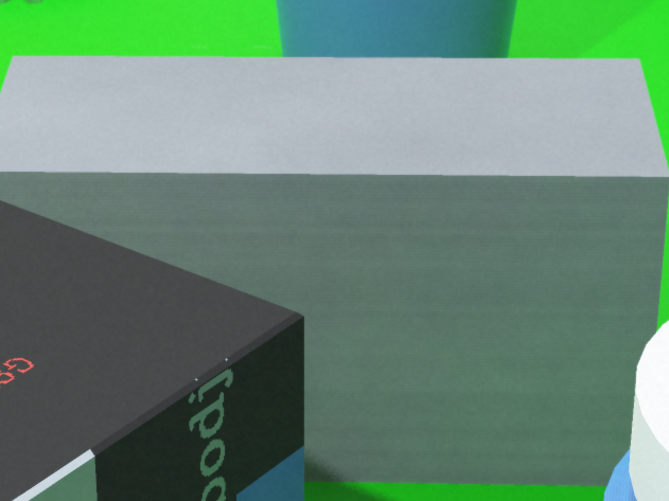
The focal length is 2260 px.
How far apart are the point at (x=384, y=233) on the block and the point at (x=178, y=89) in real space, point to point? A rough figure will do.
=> Roughly 5 cm in a straight line.
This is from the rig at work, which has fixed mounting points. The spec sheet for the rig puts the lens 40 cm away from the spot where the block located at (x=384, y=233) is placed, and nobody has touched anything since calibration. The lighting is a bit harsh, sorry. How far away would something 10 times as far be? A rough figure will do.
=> Going by the figure you gave, it's 400 cm.
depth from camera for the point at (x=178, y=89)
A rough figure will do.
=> The camera is 43 cm from the point at (x=178, y=89).
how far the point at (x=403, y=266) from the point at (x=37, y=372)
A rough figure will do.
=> 10 cm
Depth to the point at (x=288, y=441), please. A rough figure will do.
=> That's 34 cm.
